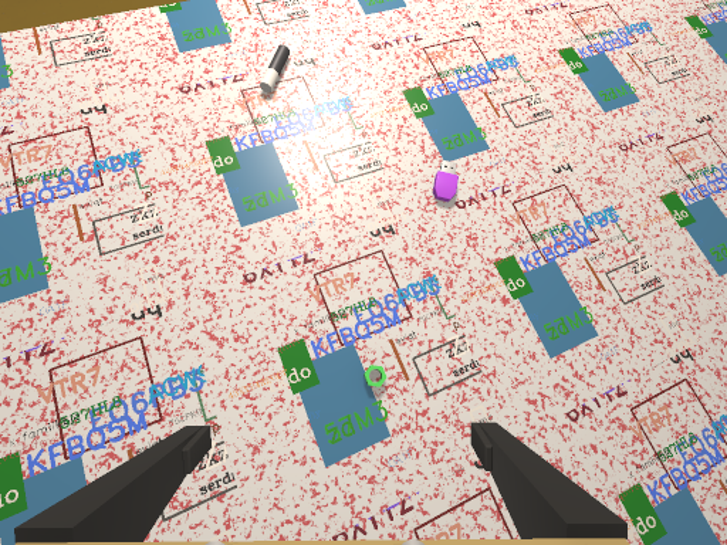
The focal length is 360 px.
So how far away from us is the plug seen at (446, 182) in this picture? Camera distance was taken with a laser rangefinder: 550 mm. 550 mm
